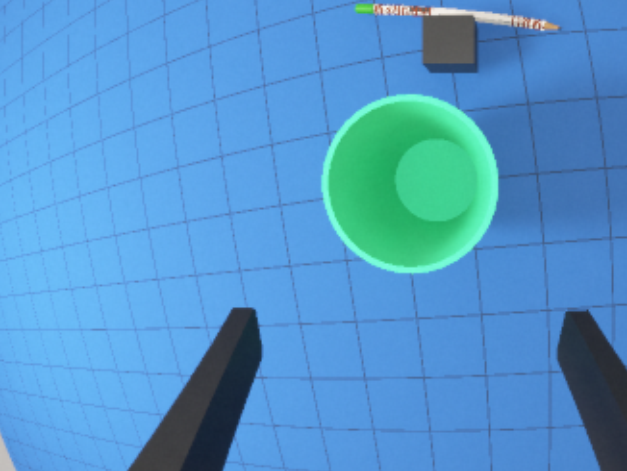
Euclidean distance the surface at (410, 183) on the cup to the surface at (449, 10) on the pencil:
116 mm.
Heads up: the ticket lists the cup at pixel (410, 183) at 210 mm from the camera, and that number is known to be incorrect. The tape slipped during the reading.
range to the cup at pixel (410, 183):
297 mm.
